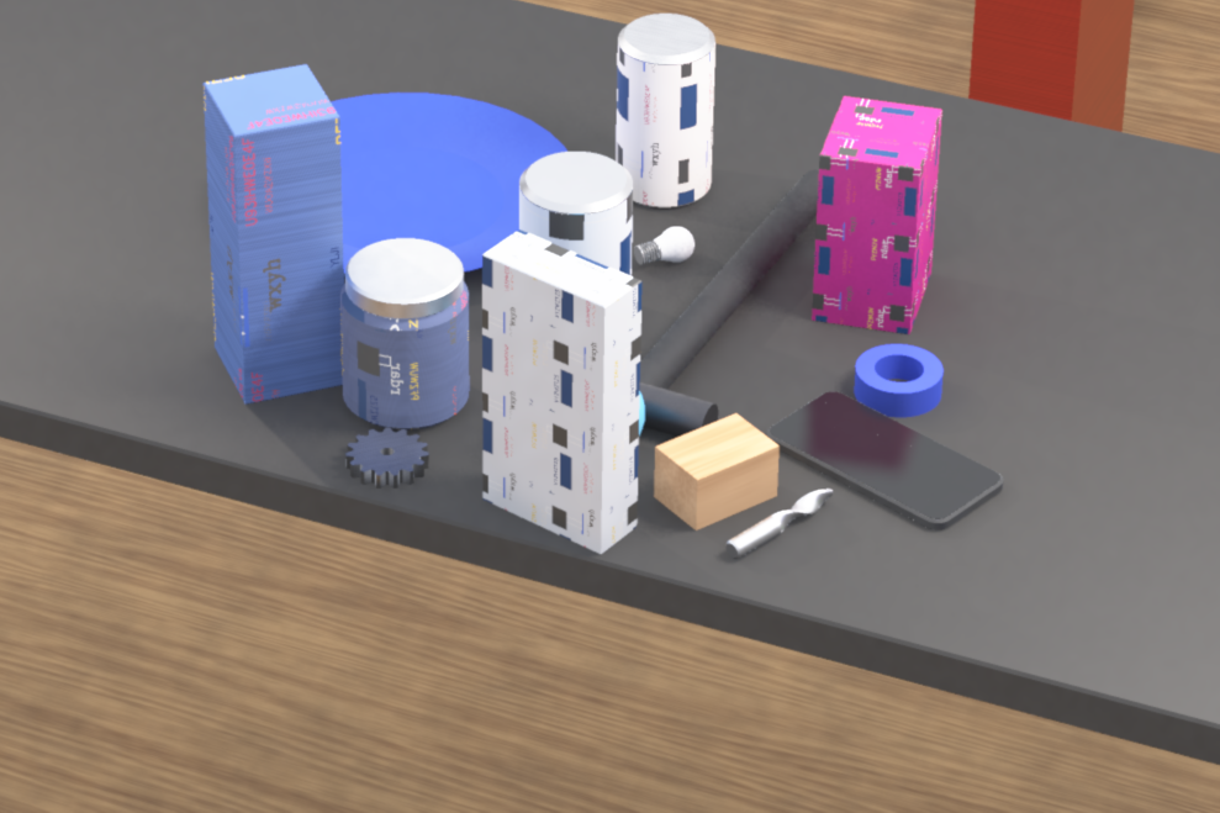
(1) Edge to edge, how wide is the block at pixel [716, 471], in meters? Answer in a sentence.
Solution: The true width of the block at pixel [716, 471] is 0.06 m.
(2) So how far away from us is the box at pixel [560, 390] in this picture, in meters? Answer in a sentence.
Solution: Relative to the camera, the box at pixel [560, 390] sits at a depth of 2.65 m.
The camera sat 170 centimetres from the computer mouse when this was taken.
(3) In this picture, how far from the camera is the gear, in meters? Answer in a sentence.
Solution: The camera depth at the gear is 2.76 m.
